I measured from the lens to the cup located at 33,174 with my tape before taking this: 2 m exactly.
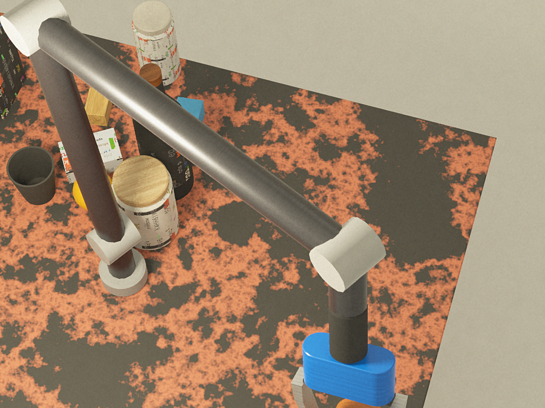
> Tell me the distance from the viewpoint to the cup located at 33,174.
Measured from the camera, the cup located at 33,174 is 2 m away.
